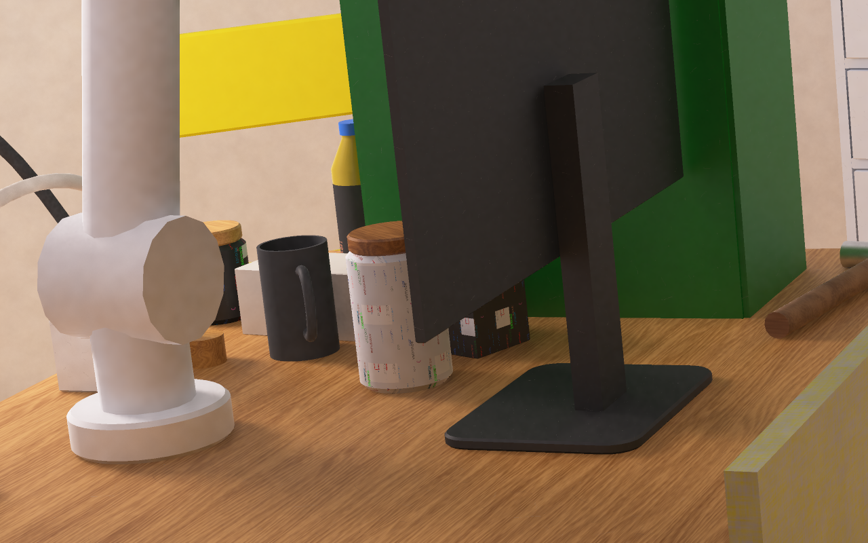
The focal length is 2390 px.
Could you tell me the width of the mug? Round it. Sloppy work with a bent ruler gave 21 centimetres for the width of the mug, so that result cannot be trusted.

Approximately 7 centimetres.

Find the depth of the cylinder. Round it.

Roughly 227 centimetres.

